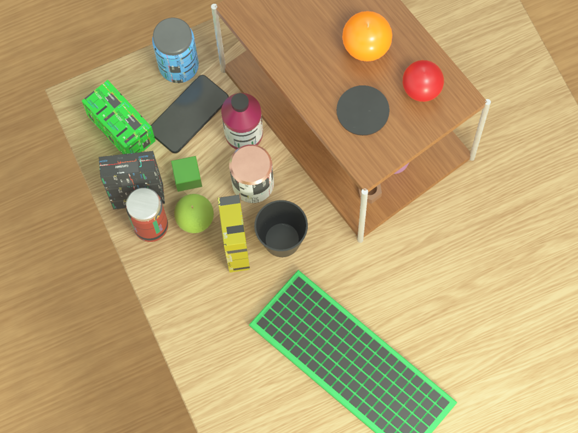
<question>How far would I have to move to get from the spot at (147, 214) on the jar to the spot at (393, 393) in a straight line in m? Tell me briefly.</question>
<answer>About 0.52 m, straight-line.</answer>
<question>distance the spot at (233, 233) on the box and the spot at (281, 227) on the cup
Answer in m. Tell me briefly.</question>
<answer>approx 0.19 m</answer>
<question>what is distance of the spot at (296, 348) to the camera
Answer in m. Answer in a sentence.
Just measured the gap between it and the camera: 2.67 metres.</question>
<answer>The camera is 2.67 m from the spot at (296, 348).</answer>
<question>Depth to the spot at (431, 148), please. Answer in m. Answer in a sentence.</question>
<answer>The camera is 2.77 m from the spot at (431, 148).</answer>
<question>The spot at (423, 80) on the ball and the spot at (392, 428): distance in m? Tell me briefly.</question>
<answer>0.6 m</answer>
